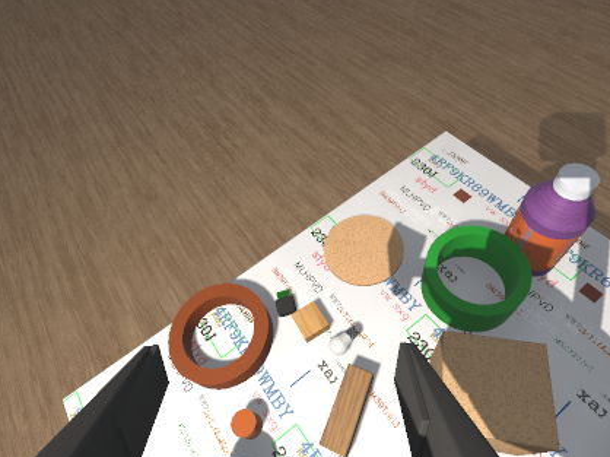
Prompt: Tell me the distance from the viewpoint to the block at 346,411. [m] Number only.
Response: 0.337

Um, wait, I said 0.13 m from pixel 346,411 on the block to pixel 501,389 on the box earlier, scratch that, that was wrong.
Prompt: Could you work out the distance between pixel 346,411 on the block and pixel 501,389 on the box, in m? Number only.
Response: 0.132

